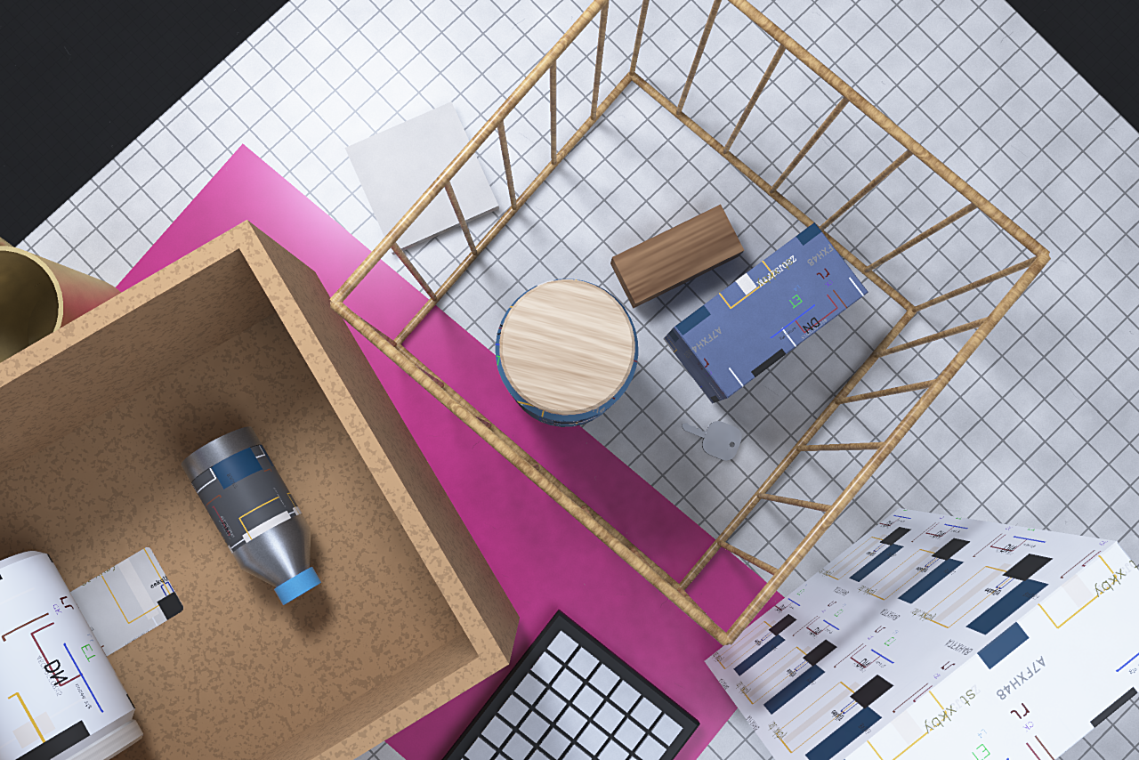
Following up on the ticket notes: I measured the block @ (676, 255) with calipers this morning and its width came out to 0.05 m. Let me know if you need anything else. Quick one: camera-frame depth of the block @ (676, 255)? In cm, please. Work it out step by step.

True size = 5.0 cm (from the question)
Edges: (665, 232), (689, 280)
Size in pixels = sqrt((689 - 665)**2 + (280 - 232)**2) = 54 px
Focal length ~ 1020 px
Depth = focal length * true size / size in pixels = 1020 * 5.0 / 54 = 94.4 cm
